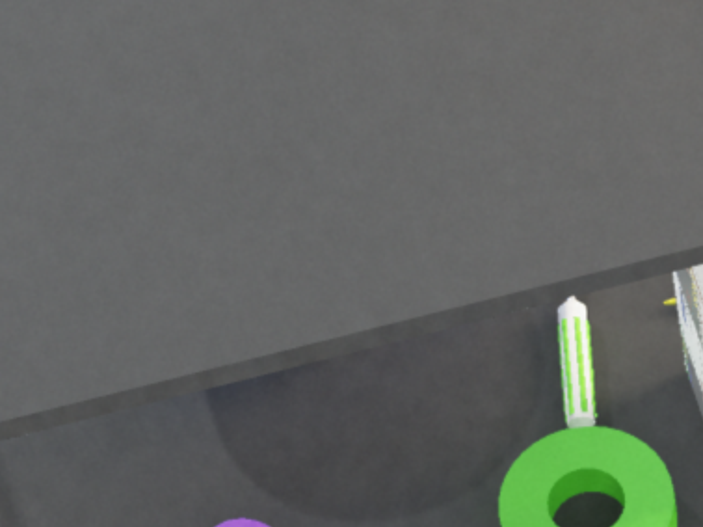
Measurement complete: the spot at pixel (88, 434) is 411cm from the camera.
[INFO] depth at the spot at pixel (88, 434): 411cm.
